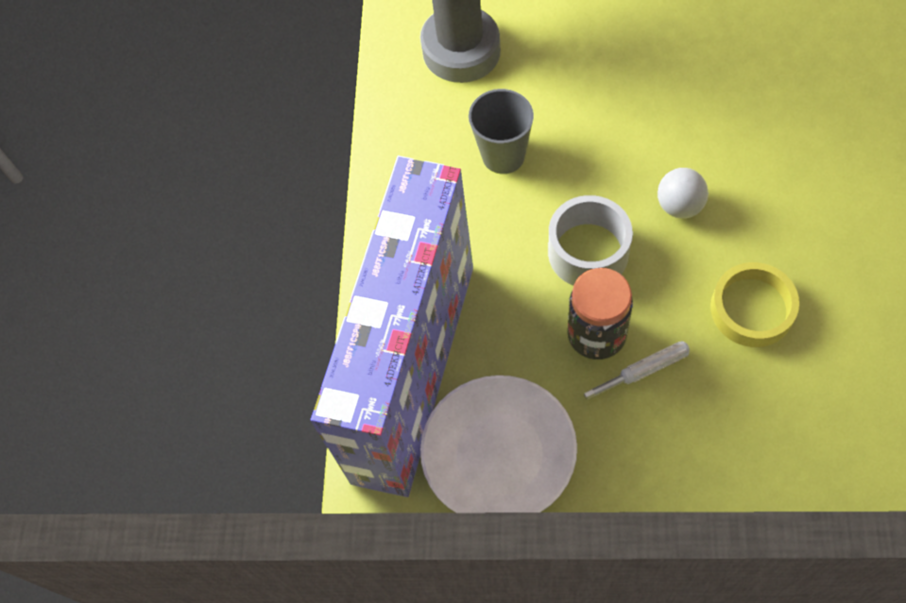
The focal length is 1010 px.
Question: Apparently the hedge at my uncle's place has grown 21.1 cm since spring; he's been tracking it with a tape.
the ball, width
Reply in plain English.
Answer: It's about 5.5 cm across.

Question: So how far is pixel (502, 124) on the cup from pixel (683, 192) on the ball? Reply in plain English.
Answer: My estimate is 23.3 cm.

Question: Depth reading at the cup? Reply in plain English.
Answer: I'd estimate 118 cm.

